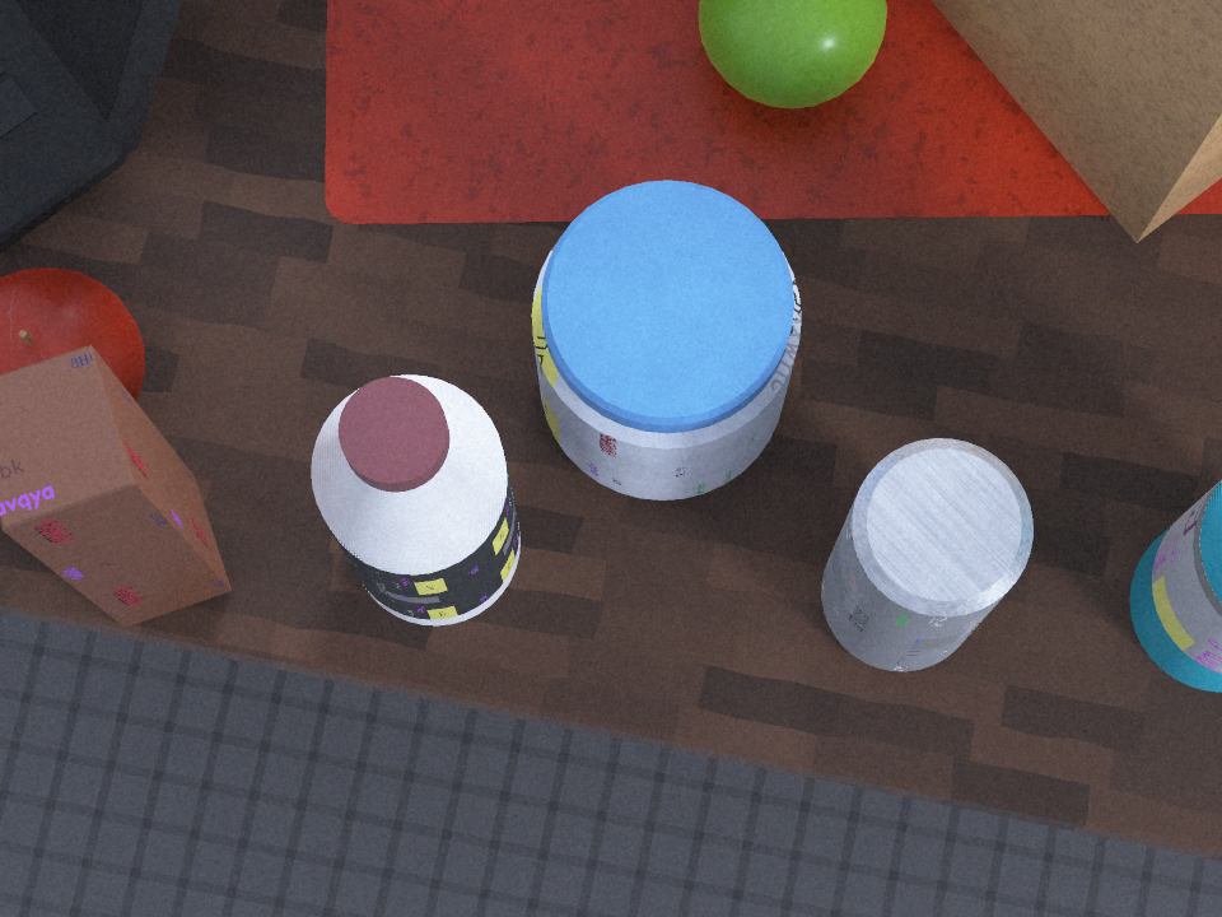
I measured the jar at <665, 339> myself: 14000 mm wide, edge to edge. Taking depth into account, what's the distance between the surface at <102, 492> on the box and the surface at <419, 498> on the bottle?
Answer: About 90 mm apart.
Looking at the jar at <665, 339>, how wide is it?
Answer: 14000 mm can't be right. It looks like about 82 mm.
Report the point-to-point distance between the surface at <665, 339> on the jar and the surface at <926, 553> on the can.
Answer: Approximately 105 mm.
